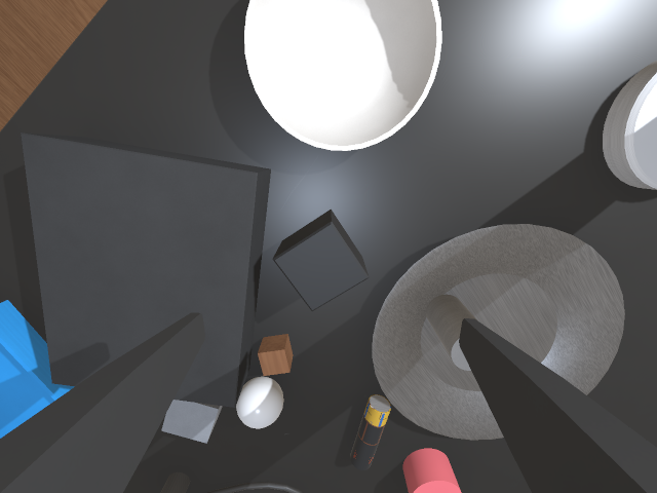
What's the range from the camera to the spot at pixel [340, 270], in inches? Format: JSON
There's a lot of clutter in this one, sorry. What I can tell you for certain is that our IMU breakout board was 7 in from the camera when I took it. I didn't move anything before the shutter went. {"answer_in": 8}
